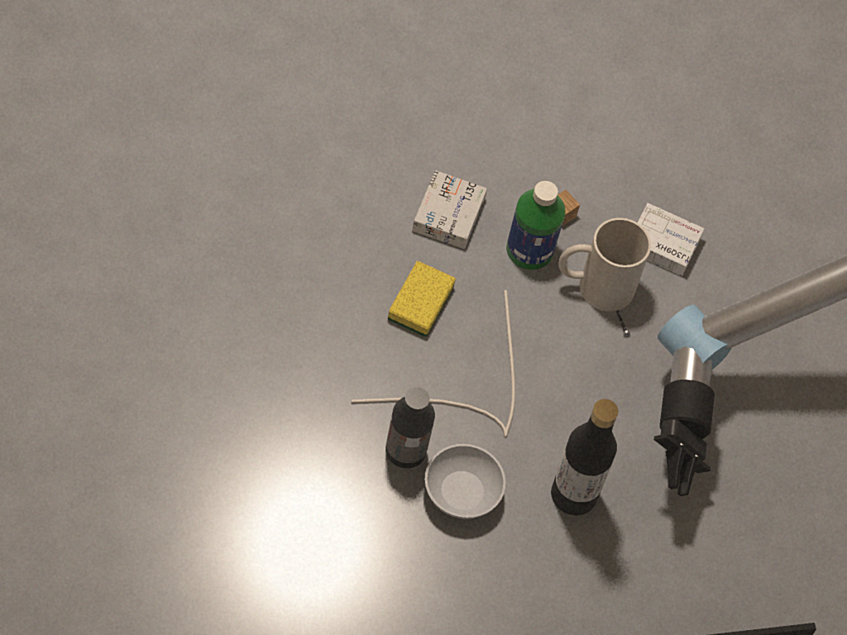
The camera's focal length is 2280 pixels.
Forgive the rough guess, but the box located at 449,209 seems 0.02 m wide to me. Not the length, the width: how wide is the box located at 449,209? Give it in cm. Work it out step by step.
Depth ≈ 303.1 cm
Edge pixels: (423, 200), (476, 219)
Size in the image = √((476 − 423)² + (219 − 200)²) = 56 px
Actual size = depth × size in the image / focal length = 303.1 × 56 / 2280 = 7.4 cm
